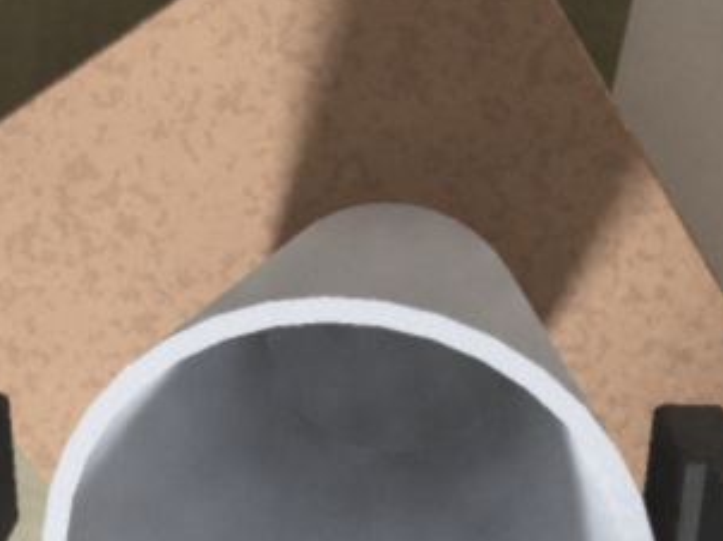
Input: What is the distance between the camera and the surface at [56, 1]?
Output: approx. 24.1 centimeters
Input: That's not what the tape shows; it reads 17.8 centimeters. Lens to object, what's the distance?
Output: 17.8 centimeters
